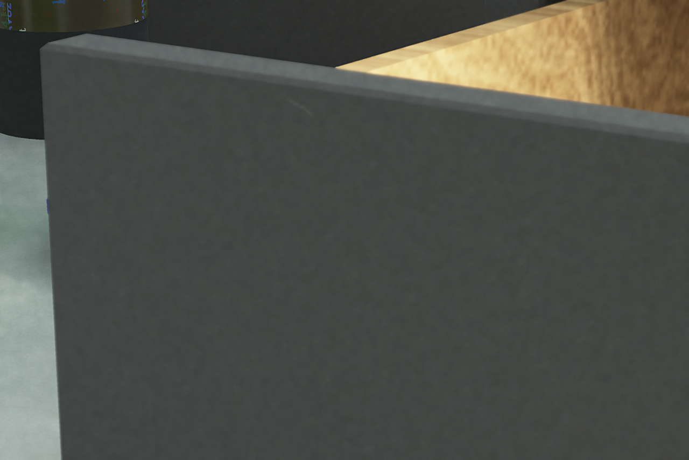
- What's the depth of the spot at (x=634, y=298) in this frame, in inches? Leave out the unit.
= 13.1
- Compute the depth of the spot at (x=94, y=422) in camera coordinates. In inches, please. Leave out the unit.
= 16
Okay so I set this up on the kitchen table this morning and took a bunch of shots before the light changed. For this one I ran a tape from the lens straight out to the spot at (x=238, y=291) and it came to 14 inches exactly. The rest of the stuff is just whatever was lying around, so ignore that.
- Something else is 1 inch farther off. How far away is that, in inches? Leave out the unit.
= 15
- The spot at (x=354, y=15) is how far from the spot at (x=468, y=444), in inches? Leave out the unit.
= 30.8
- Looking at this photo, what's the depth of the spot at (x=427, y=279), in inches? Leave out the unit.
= 13.1
